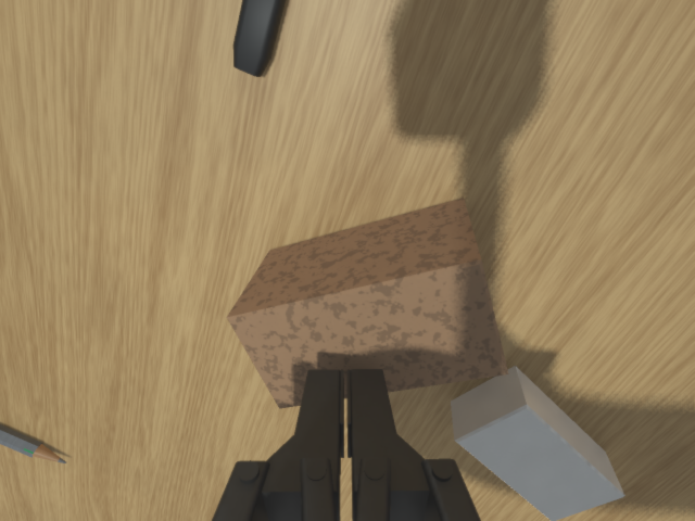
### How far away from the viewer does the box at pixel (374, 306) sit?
11.7 cm.

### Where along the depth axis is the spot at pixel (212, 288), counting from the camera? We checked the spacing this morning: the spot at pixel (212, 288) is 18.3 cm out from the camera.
18.3 cm.

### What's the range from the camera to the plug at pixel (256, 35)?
12.5 cm.

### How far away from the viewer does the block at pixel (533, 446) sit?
17.1 cm.

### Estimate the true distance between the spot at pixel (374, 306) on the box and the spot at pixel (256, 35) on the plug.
8.8 cm.

